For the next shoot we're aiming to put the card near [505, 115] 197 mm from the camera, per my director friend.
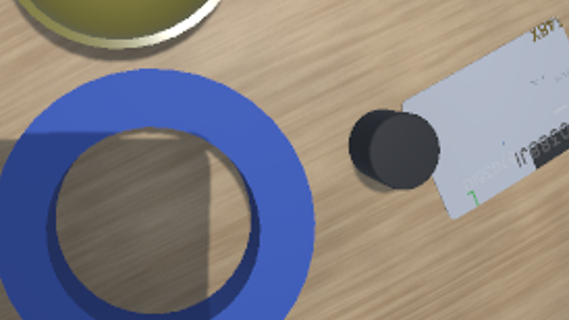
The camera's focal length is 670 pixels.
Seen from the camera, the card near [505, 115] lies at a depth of 275 mm.
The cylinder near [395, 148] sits 239 mm from the camera.
